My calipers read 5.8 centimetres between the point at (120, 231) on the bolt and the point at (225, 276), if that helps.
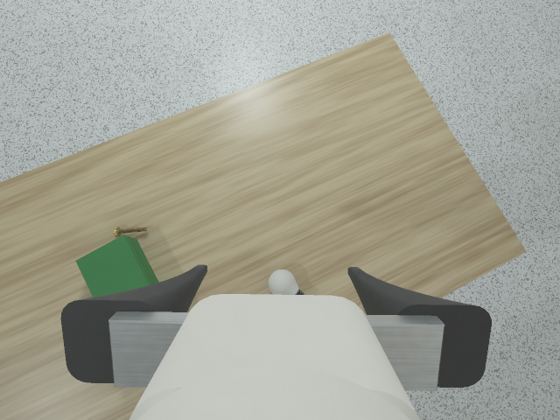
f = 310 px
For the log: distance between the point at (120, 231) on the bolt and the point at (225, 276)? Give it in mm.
58 millimetres

